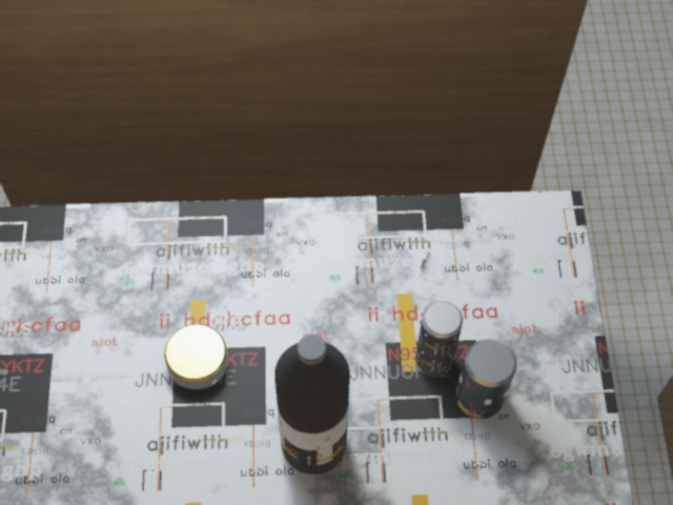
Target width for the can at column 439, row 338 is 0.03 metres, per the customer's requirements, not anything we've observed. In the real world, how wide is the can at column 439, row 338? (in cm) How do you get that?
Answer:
Distance ≈ 147.3 cm
Edge pixels: (418, 334), (457, 342)
Size in the image = √((457 − 418)² + (342 − 334)²) = 40 px
Focal length ≈ 1140 px
Real size = distance × size in the image ÷ focal length = 147.3 × 40 ÷ 1140 = 5.2 cm
